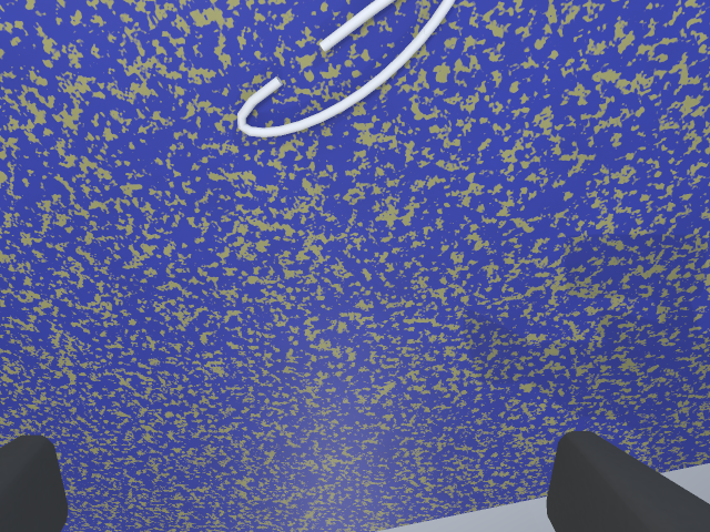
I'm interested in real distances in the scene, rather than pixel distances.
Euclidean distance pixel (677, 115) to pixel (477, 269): 161 mm.
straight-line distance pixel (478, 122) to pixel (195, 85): 184 mm.
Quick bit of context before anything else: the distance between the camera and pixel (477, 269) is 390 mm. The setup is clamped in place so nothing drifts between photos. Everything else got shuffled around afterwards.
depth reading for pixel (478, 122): 319 mm.
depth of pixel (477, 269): 390 mm.
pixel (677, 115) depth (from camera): 321 mm.
